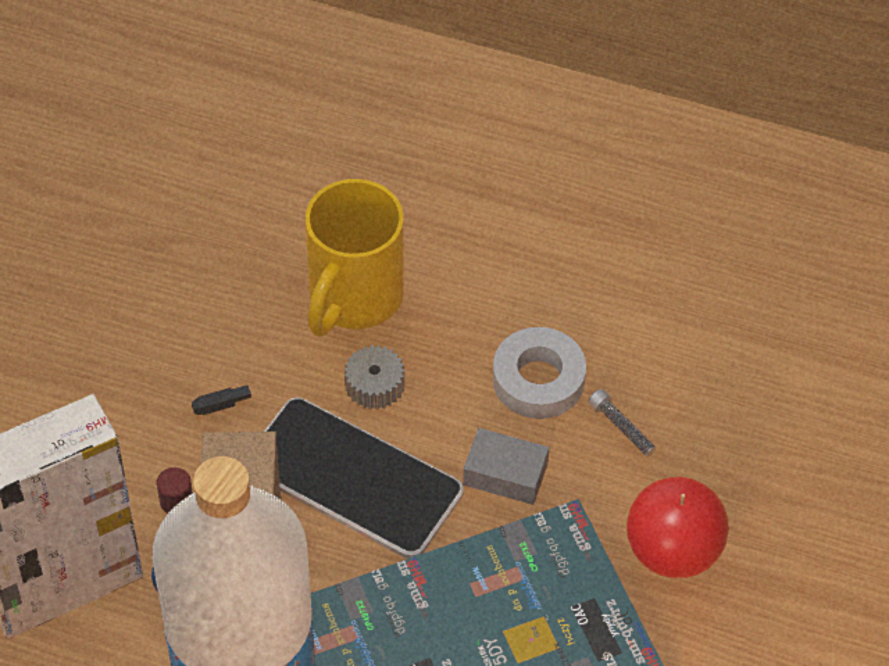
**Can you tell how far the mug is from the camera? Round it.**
1.7 meters.

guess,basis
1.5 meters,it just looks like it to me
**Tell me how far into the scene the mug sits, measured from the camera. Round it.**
1.7 meters.

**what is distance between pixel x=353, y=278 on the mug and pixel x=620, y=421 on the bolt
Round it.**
0.2 meters.

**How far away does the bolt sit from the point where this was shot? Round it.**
1.7 meters.

